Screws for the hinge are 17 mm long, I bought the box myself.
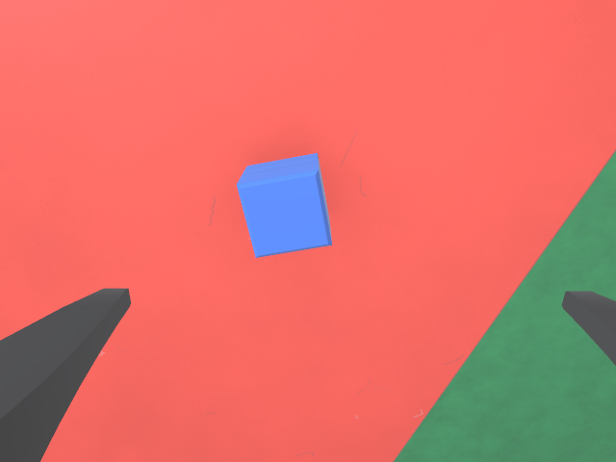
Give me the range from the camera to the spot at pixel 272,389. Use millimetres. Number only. 205
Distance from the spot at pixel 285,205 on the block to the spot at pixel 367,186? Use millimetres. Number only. 40
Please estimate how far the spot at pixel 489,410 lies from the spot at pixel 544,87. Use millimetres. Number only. 1044
